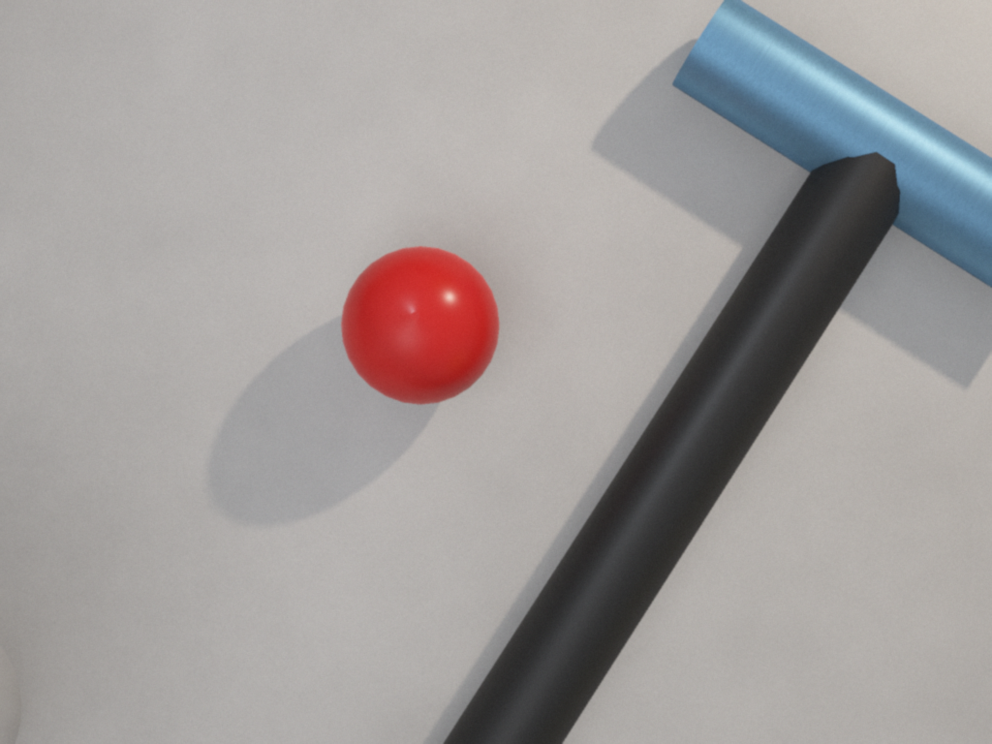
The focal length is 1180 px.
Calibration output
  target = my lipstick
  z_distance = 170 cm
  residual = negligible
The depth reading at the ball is 27 cm.
